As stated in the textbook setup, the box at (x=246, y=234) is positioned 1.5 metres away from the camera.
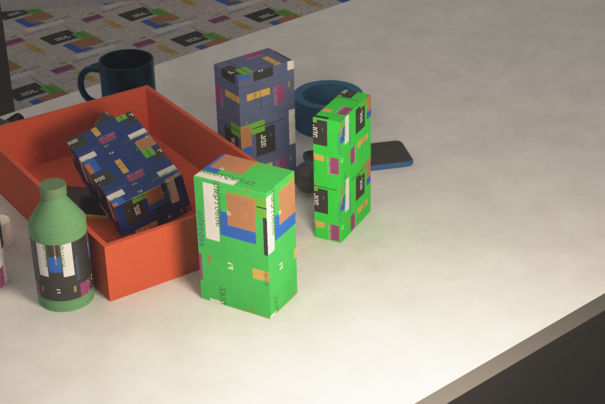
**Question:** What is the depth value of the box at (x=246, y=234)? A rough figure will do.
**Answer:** 1.5 metres

